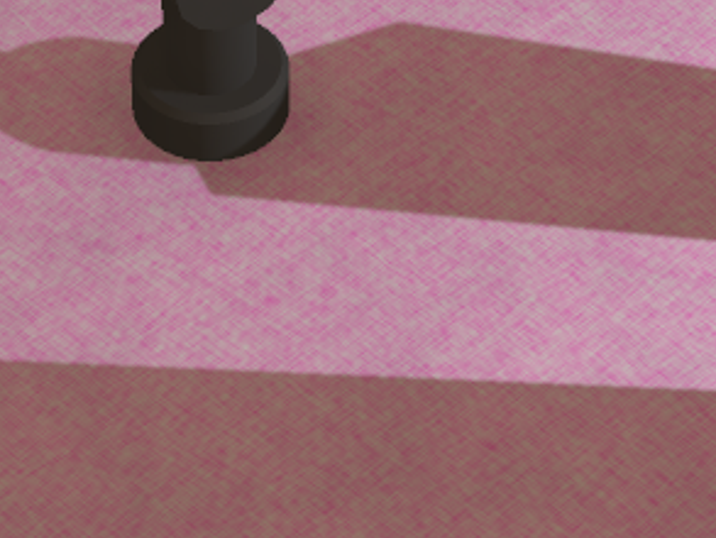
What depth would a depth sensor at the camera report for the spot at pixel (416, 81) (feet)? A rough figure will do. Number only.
10

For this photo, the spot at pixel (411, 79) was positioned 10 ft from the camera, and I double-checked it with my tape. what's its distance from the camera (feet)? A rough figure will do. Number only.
10

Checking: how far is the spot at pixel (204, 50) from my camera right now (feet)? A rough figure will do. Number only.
10

